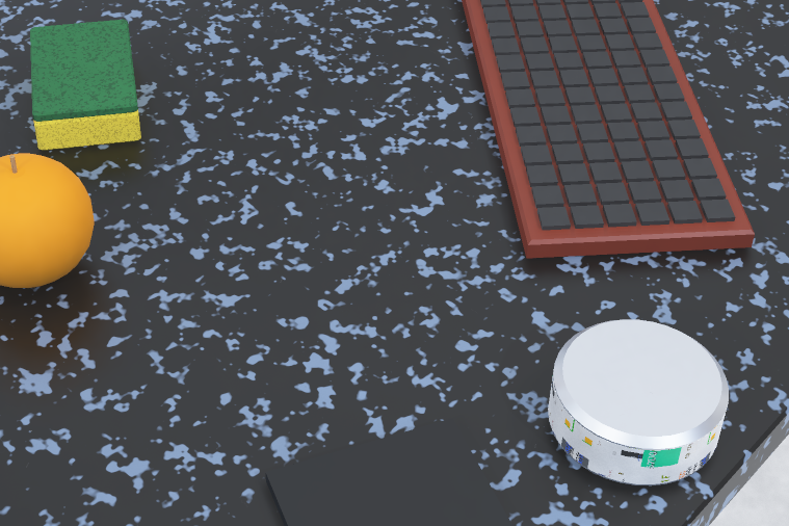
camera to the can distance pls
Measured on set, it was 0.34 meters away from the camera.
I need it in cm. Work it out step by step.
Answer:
Distance = 34.0 cm (as stated)
So the depth is 34.0 cm.
